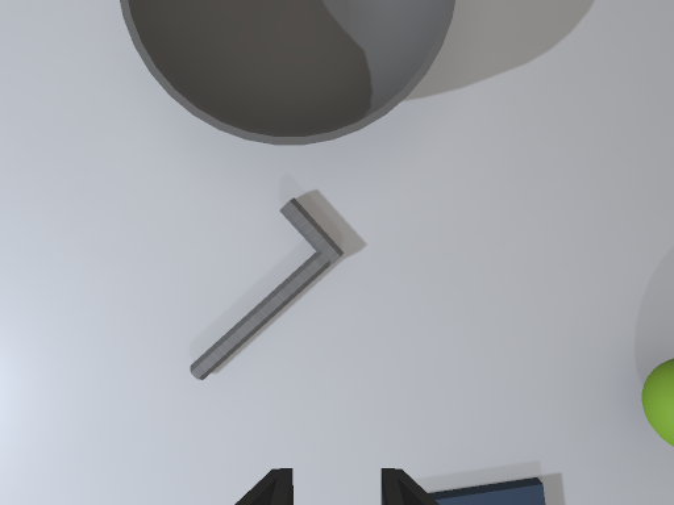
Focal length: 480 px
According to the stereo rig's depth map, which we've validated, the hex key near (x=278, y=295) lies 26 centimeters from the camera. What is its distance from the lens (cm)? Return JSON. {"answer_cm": 26}
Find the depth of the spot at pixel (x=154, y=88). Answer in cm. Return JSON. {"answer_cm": 26.1}
